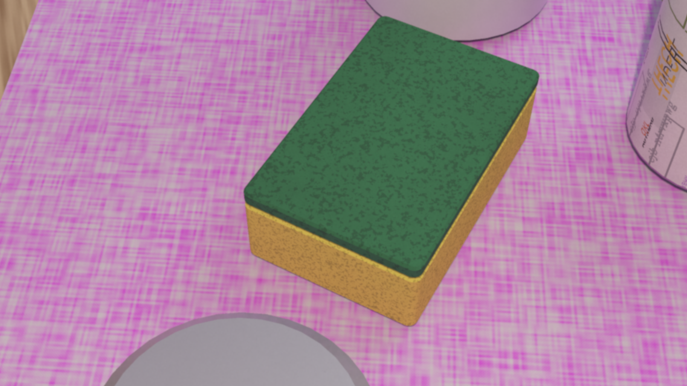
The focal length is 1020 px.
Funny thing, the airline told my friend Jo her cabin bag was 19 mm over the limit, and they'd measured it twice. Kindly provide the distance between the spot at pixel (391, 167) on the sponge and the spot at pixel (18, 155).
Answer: around 164 mm
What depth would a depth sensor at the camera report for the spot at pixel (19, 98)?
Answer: around 450 mm
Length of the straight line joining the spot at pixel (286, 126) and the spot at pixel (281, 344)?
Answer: around 217 mm
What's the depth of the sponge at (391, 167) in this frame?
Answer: around 374 mm
